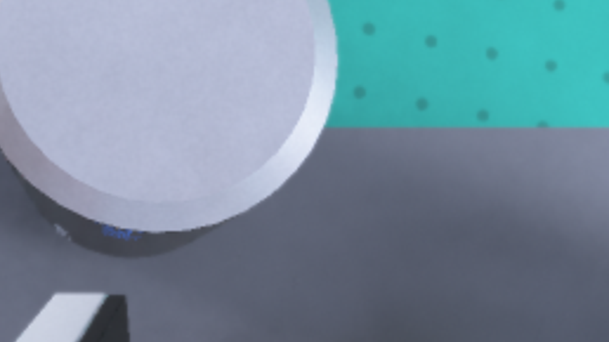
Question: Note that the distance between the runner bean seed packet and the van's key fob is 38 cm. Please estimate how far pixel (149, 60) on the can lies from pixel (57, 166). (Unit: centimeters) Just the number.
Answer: 2

